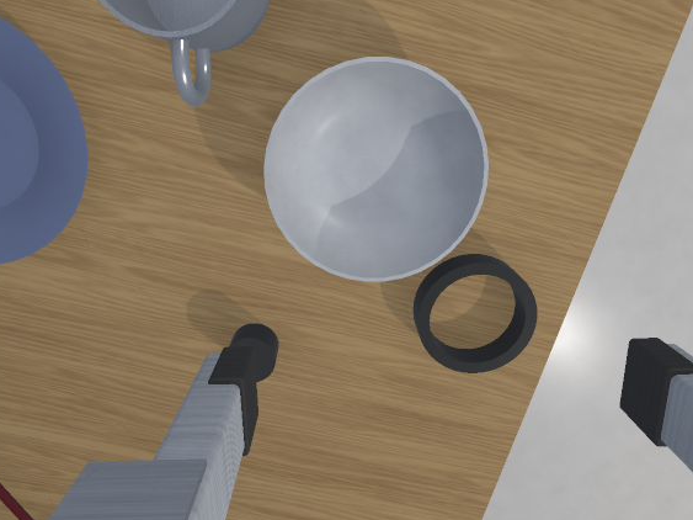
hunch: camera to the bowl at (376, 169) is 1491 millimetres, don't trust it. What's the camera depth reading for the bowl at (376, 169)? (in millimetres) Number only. 387
